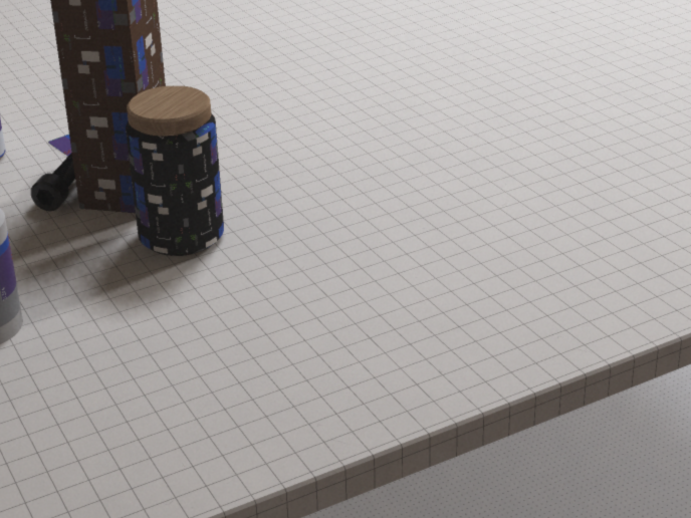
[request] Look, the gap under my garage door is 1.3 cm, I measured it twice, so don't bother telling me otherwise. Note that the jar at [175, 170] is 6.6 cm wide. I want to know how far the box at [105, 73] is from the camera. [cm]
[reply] The z-distance from the camera to the box at [105, 73] is 98.6 cm.
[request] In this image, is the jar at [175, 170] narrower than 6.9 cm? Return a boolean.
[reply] true
